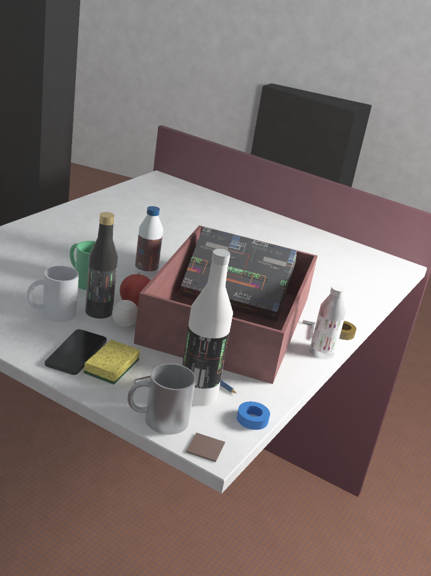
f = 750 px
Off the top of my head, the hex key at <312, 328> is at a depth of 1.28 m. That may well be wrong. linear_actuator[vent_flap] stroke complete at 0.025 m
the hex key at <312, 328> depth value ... 1.7 m
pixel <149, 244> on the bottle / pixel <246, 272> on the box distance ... 0.25 m
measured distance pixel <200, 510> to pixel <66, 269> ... 1.09 m
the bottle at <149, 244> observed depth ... 1.78 m
